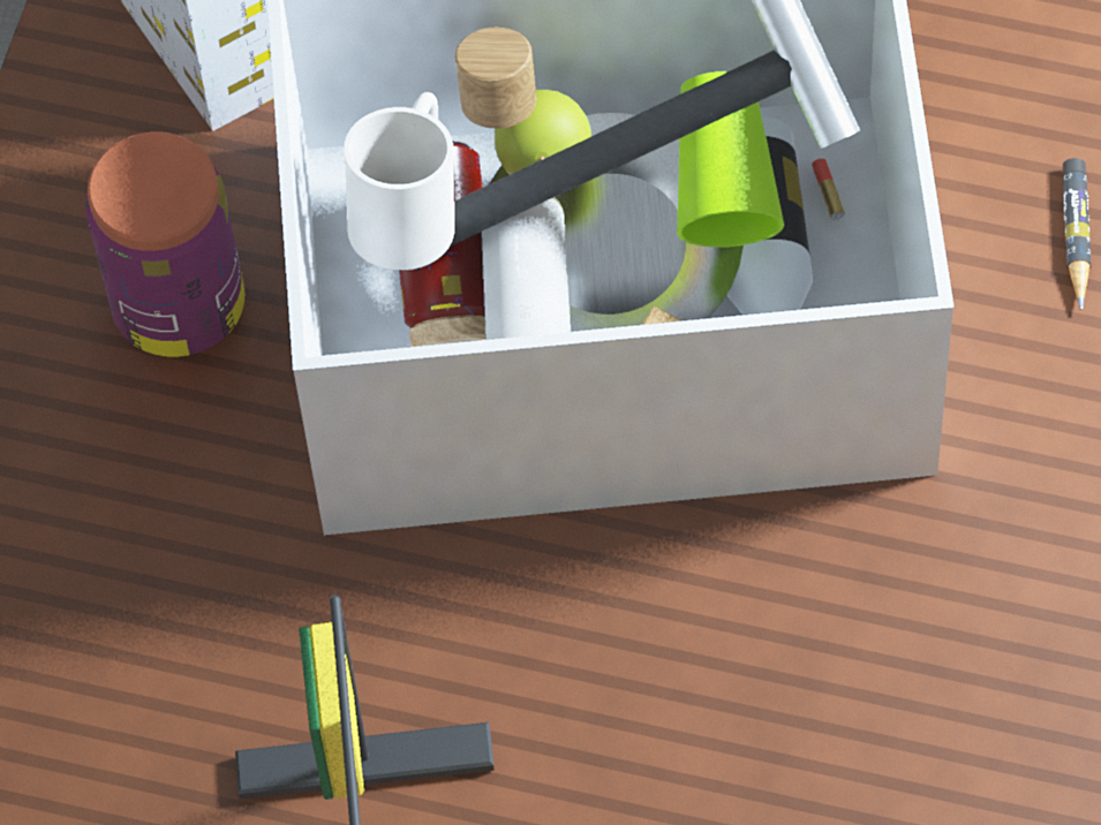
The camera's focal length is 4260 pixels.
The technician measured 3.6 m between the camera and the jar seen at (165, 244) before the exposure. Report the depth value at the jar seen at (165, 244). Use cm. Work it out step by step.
Distance ~ 360.0 cm (as stated)
There's nothing to calculate: the depth is 360.0 cm.
